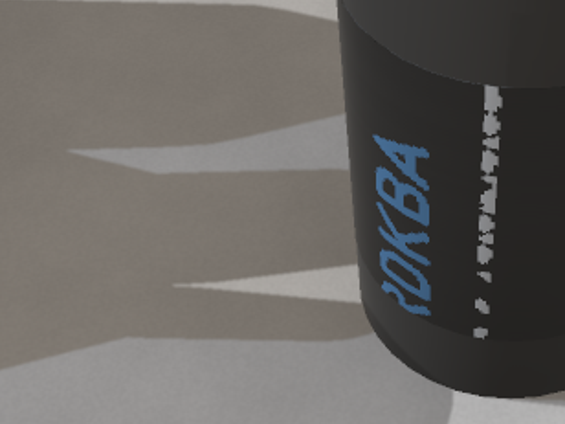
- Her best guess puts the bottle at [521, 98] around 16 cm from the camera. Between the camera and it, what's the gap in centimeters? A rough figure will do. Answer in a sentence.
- The bottle at [521, 98] is at a depth of 13 cm.
